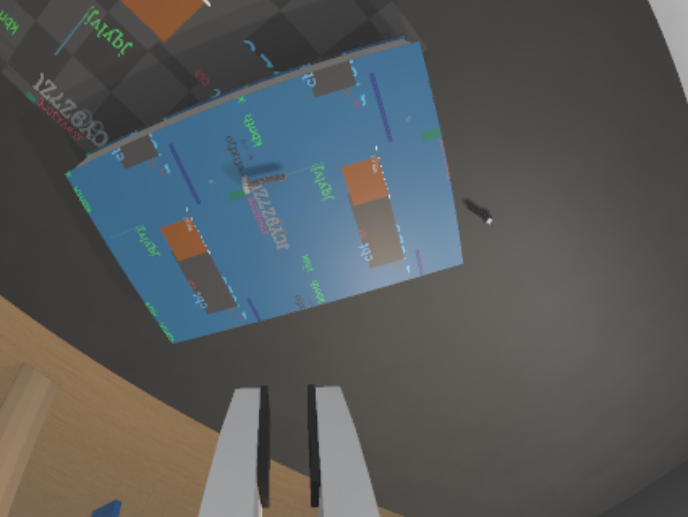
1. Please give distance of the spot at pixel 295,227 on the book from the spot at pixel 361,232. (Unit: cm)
Roughly 3.9 centimetres in a straight line.
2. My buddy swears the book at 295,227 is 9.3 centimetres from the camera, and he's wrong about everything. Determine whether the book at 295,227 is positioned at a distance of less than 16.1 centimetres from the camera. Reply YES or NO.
NO
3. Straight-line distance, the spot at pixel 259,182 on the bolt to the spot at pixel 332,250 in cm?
About 6.4 centimetres.
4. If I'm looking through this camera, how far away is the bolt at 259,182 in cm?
Estimated at 23.2 centimetres.
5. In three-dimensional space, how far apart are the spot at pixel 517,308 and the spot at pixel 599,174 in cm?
About 13.1 centimetres.
